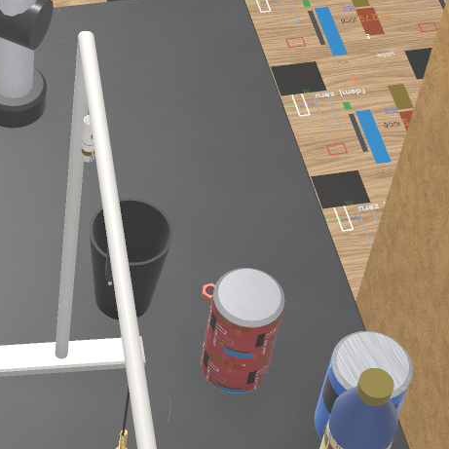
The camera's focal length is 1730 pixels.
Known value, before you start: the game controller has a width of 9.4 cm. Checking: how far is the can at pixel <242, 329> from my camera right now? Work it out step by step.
Real size ≈ 6.4 cm
Edge pixels: (208, 323), (275, 337)
Size in the image = √((275 - 208)² + (337 - 323)²) = 68 px
Depth = focal length × real size / size in the image = 1730 × 6.4 / 68 = 162.8 cm
